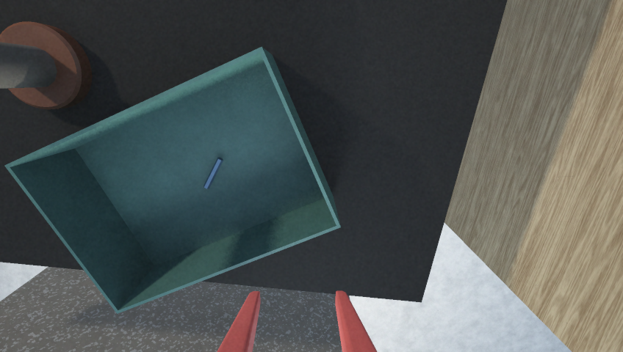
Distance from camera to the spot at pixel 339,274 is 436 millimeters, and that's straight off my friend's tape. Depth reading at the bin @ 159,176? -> about 384 millimeters
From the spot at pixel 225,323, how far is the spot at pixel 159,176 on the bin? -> about 576 millimeters
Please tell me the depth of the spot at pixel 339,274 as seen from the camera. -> 436 millimeters
